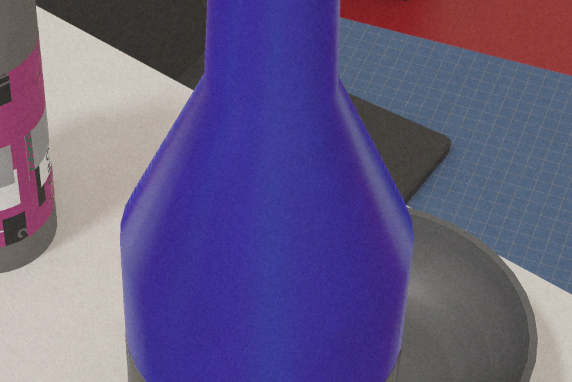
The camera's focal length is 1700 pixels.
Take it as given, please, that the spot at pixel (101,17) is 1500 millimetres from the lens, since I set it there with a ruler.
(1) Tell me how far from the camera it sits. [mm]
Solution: The distance from the camera to the spot at pixel (101,17) is 1500 millimetres.
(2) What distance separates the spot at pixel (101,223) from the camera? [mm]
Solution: In camera coordinates, the spot at pixel (101,223) has a depth of 813 millimetres.
